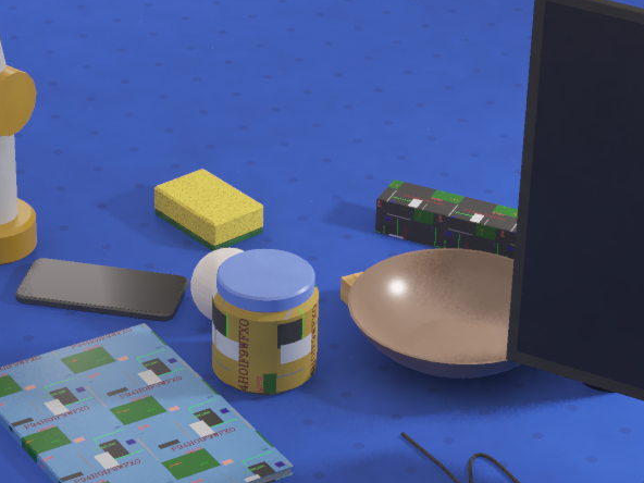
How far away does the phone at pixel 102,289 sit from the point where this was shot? The phone at pixel 102,289 sits about 2.14 meters away.
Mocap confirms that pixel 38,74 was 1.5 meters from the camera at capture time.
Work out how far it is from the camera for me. That's 1.5 meters.
